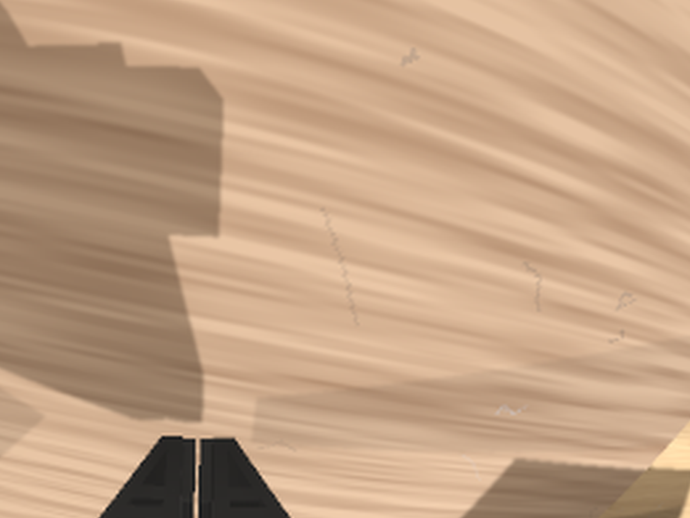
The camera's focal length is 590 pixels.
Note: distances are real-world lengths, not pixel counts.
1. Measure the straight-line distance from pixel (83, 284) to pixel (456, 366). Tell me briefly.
Around 7.2 centimeters, point to point.
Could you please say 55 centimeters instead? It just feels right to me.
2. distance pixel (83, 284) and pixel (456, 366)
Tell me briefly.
About 7.2 centimeters.
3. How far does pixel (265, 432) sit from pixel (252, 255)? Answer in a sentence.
I get 4.3 centimeters.
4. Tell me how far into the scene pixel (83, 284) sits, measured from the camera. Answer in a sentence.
The depth is 9.1 centimeters.
